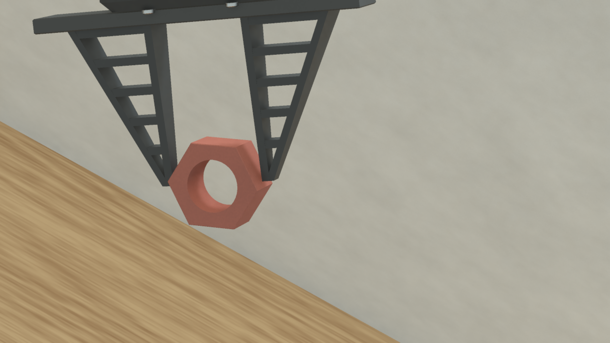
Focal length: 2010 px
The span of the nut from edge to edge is 35 millimetres.
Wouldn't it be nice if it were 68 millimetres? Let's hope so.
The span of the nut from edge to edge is 35 millimetres.
